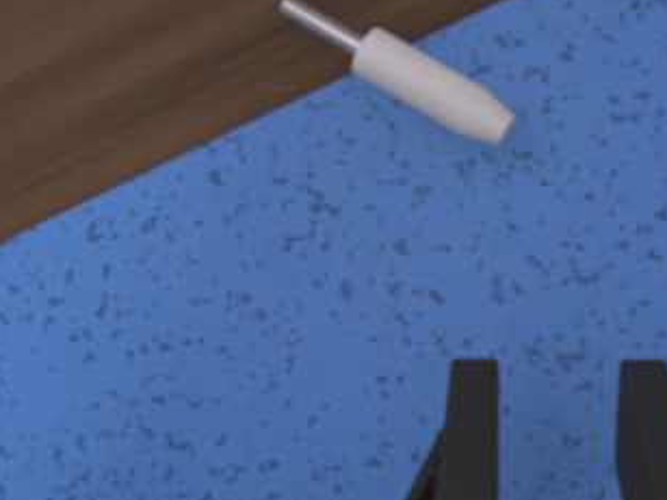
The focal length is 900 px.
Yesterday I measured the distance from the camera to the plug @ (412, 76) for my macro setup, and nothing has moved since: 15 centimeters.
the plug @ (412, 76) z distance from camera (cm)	15
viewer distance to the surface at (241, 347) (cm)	17
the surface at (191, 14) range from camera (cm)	17
